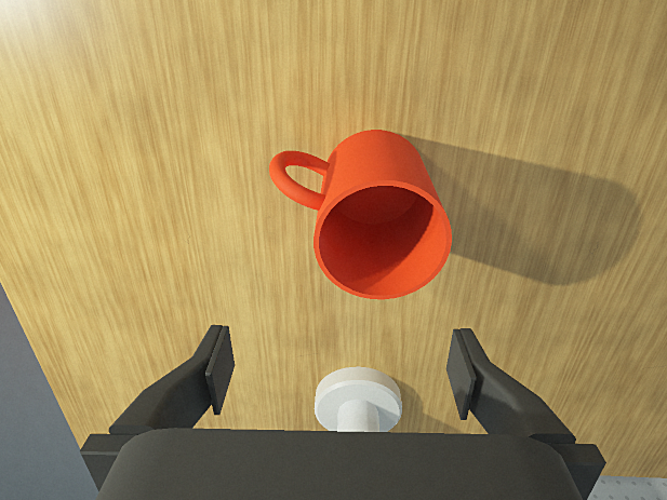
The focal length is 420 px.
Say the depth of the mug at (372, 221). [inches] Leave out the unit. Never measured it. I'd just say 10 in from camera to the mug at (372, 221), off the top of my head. 13
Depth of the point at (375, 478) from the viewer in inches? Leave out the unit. 4
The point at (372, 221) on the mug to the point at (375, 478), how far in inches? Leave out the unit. 10
